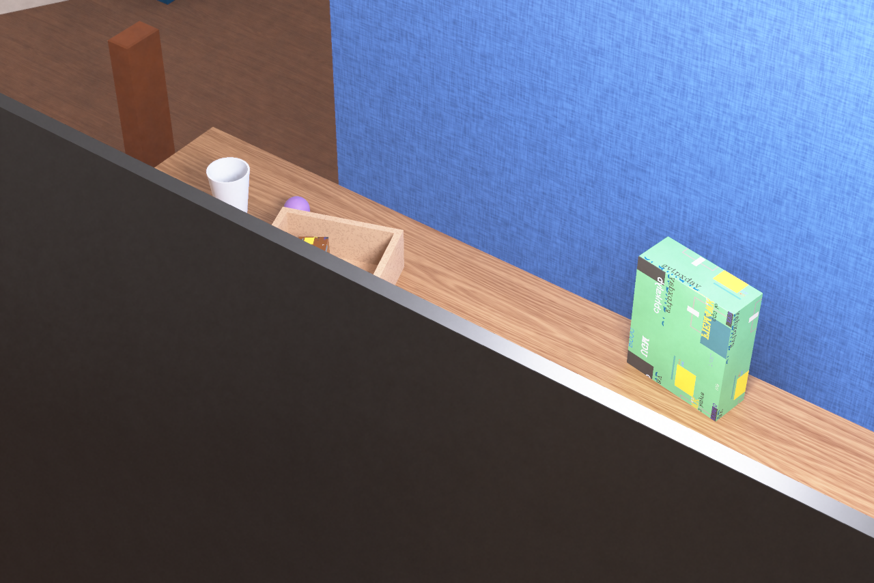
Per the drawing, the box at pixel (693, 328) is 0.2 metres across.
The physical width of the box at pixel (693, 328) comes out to 0.2 metres.
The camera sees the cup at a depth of 2.8 metres.
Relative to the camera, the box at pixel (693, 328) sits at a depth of 2.4 metres.
